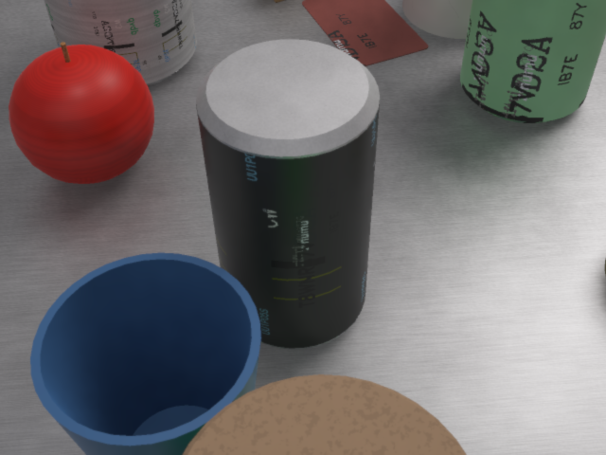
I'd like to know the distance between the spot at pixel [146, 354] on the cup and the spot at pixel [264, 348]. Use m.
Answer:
roughly 0.065 meters
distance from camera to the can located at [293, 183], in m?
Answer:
roughly 0.264 meters
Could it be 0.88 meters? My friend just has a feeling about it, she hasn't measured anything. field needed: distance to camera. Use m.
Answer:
roughly 0.264 meters
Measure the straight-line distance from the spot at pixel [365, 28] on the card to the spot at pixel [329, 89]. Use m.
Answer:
roughly 0.256 meters
